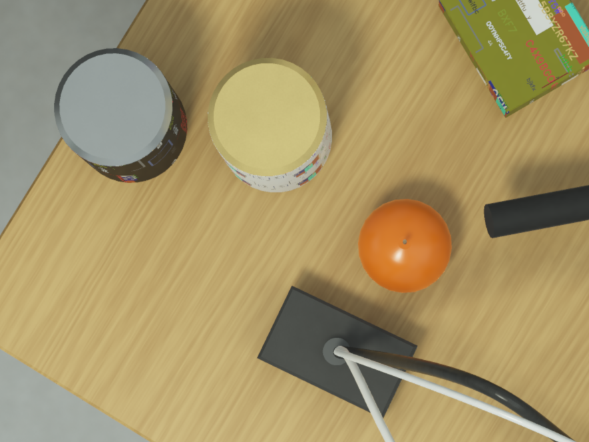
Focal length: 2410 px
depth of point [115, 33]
2.53m
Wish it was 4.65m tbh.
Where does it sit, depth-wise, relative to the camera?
2.53m
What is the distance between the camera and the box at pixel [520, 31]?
1.57m
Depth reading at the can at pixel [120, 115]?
1.5m
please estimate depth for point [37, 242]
1.6m
